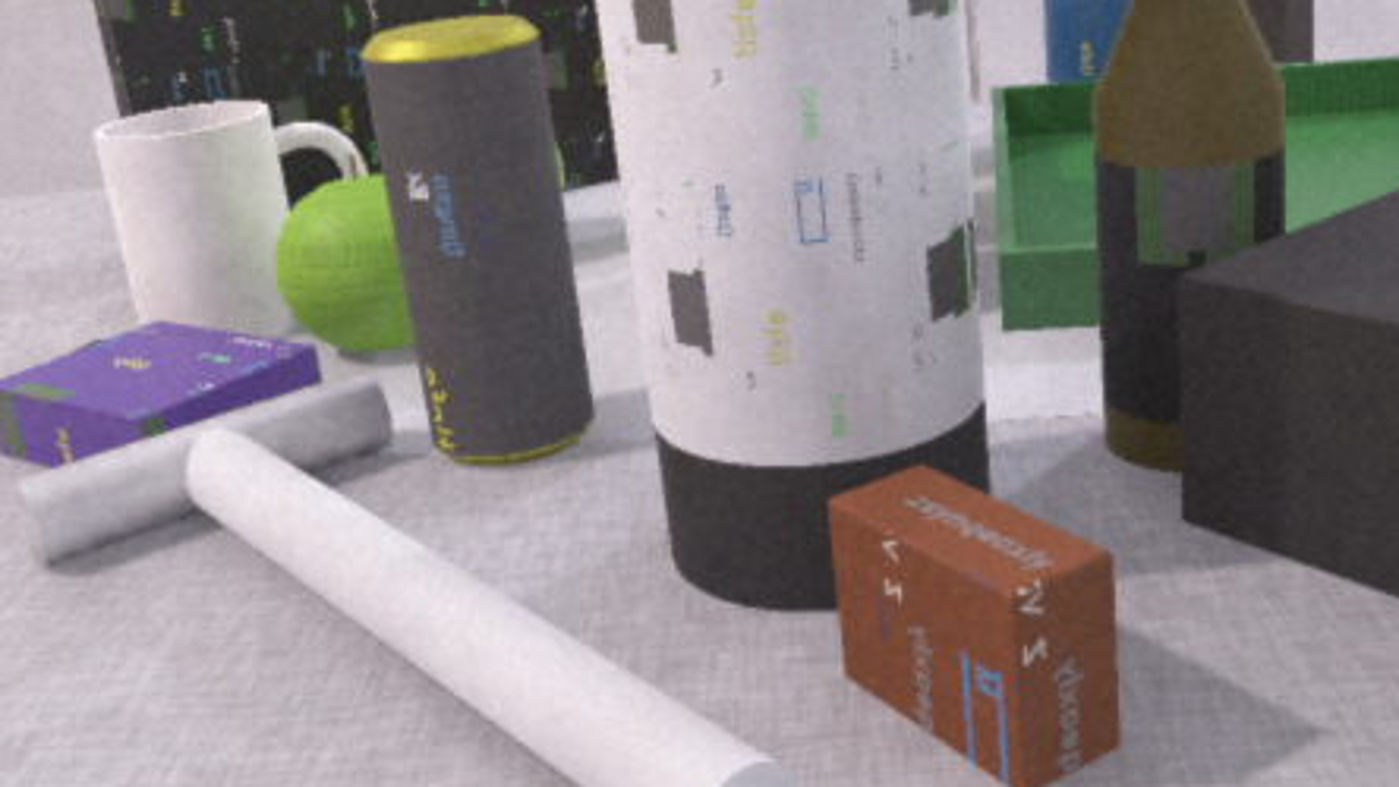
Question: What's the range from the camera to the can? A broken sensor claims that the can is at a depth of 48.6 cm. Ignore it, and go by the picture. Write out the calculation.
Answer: True size: about 5.1 cm
Opposite edges: (397, 254), (565, 229)
Size in the image = sqrt((565 - 397)^2 + (254 - 229)^2) = 170 px
Focal length: about 1650 px
Depth = focal length * true size / size in the image = 1650 * 5.1 / 170 = 49.5 cm
